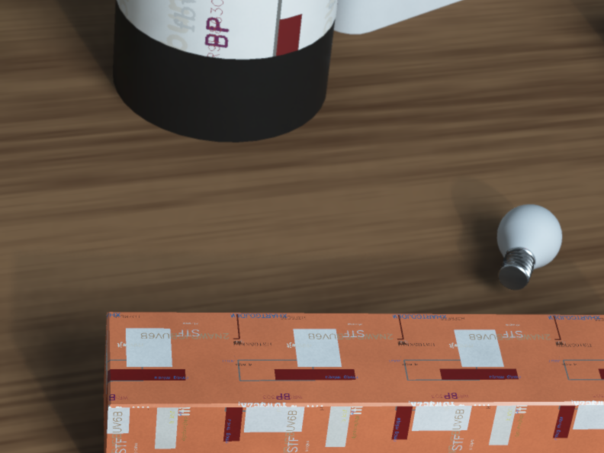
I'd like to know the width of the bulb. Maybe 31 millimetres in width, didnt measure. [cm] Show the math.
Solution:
Depth ≈ 71.9 cm
Endpoints: (499, 247), (559, 247)
Size in the image = 559 - 499 = 60 px
Focal length ≈ 1920 px
Physical size = depth · size in the image / focal length = 71.9 · 60 / 1920 = 2.2 cm
